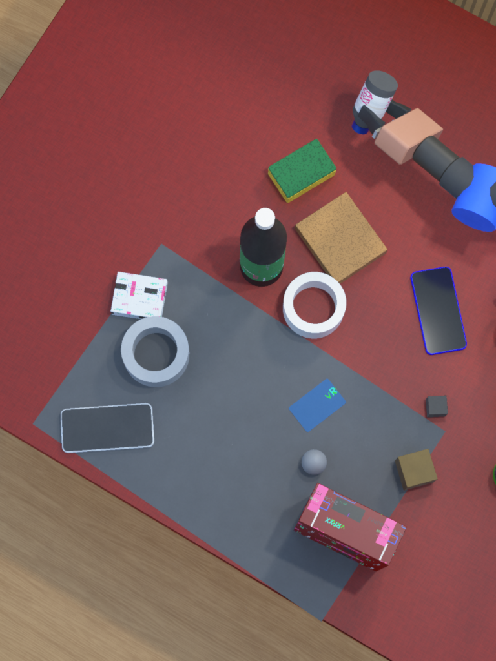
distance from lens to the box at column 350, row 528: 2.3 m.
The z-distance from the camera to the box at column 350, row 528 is 2.3 m.
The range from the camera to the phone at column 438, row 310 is 2.6 m.
